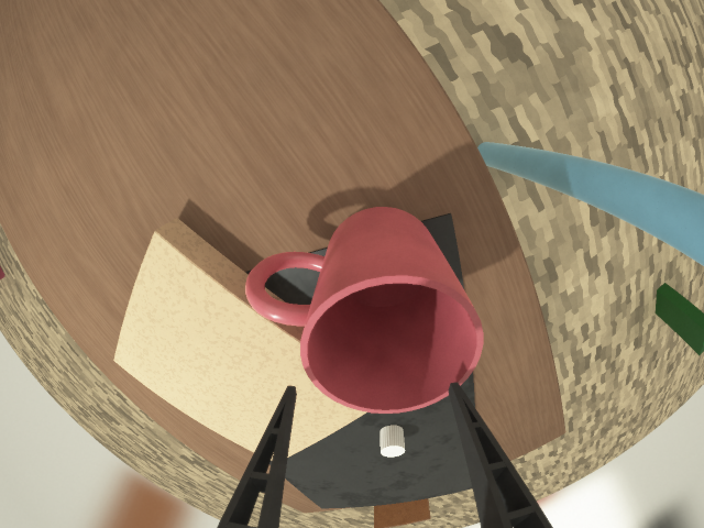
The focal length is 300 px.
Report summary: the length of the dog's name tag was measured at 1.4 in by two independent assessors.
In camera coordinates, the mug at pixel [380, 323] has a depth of 7.8 in.
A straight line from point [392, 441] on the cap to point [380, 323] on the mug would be 6.3 in long.
